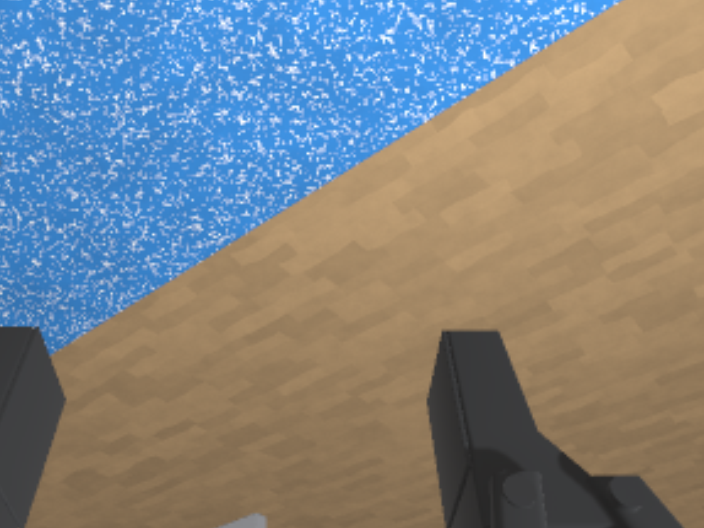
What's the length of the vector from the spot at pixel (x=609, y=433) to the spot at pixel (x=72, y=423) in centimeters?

188.7 centimetres

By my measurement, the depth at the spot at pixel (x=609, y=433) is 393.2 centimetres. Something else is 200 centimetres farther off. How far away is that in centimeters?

593.2 centimetres

